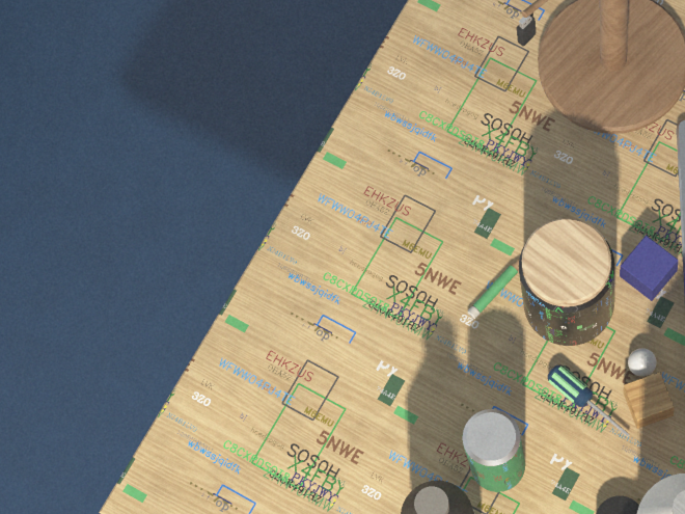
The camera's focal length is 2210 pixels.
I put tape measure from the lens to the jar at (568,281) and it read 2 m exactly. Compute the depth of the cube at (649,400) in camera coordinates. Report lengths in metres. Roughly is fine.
2.1 m.
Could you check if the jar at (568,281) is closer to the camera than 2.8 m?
Yes
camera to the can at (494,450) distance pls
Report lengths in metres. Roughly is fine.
That's 2 m.
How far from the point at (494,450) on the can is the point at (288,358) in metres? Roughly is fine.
I get 0.3 m.
